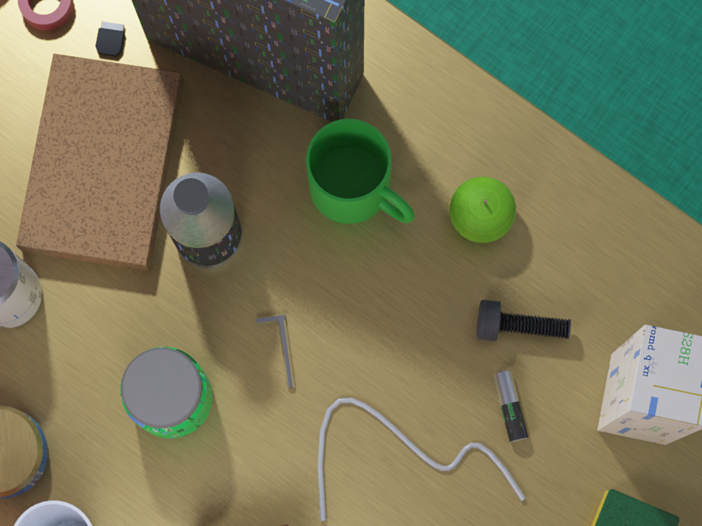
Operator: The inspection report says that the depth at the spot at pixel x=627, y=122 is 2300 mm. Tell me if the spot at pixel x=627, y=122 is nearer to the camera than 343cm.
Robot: yep
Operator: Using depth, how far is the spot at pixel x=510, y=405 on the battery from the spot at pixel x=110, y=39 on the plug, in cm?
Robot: Straight line: 53cm.
